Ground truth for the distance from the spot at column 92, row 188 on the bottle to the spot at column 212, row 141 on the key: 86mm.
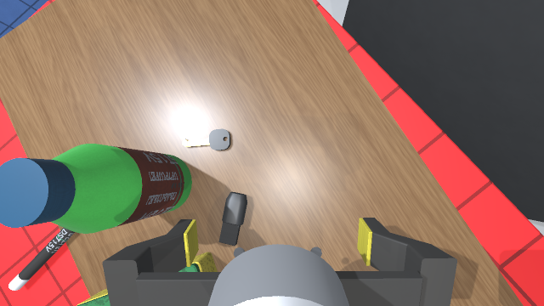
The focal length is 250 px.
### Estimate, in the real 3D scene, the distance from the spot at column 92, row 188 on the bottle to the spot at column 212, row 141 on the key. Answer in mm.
86

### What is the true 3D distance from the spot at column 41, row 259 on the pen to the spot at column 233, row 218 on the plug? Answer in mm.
148

